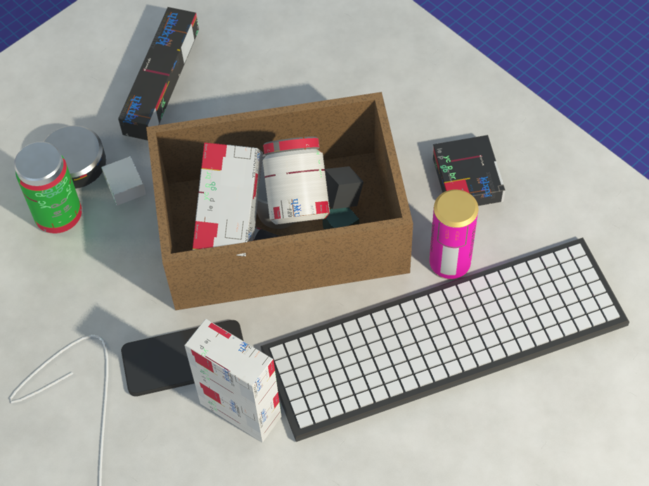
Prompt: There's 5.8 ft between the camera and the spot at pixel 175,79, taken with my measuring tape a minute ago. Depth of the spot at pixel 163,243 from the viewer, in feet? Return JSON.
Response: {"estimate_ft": 4.9}

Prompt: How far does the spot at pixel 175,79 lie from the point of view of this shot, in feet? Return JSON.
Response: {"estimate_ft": 5.8}

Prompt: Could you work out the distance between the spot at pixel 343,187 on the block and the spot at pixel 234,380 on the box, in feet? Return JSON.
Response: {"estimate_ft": 1}

